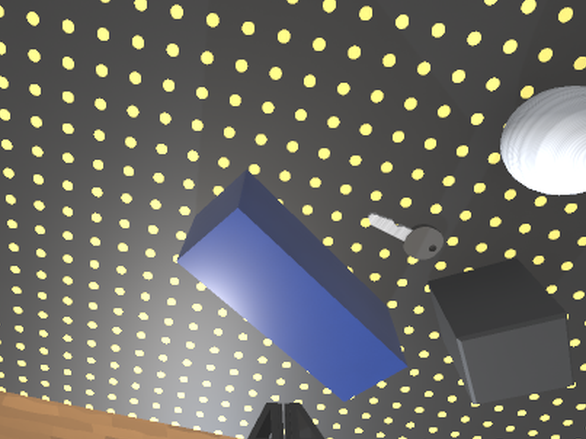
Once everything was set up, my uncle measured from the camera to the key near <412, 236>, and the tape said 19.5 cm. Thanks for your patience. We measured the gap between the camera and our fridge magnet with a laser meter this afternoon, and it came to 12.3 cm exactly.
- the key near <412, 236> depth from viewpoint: 19.5 cm.
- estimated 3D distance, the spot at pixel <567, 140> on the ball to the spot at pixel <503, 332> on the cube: 7.6 cm.
